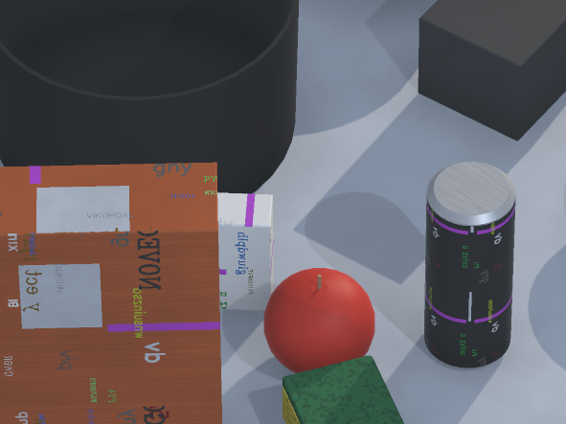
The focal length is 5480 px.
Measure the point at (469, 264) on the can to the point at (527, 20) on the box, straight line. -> roughly 0.8 ft
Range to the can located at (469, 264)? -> roughly 10.7 ft
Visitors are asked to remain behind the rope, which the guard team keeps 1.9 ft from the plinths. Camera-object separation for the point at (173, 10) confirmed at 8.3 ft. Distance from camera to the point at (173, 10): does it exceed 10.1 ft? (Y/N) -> N
